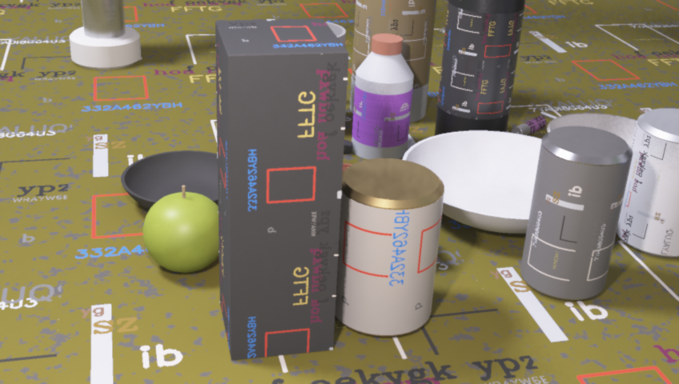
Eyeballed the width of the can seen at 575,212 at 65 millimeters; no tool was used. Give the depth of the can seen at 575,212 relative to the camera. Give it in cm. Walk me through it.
True span: about 6.4 cm
Edge pixels: (531, 204), (617, 222)
Span in pixels = sqrt((617 - 531)^2 + (222 - 204)^2) = 88 px
Focal length: about 890 px
Distance from the camera = focal length * true span / span in pixels = 890 * 6.4 / 88 = 64.7 cm
